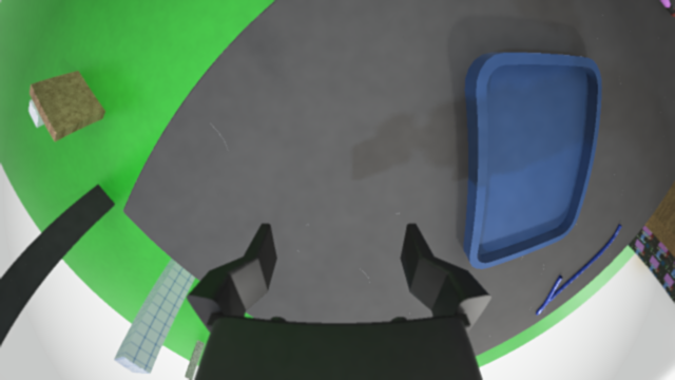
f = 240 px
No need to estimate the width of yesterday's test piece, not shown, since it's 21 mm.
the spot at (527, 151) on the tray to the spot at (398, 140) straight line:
106 mm
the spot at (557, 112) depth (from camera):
126 mm
